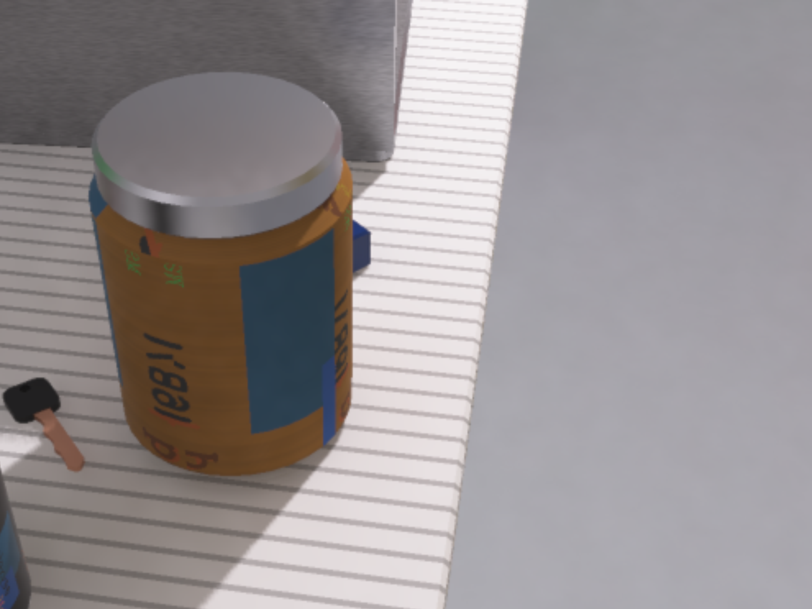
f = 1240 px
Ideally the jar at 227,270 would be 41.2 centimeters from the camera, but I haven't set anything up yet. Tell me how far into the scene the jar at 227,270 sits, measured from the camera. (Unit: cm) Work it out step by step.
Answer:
Physical size ≈ 8.1 cm
Edge pixels: (102, 274), (351, 274)
Size in the image = 351 − 102 = 249 px
Distance from the camera = focal length × physical size / size in the image = 1240 × 8.1 / 249 = 40.3 cm
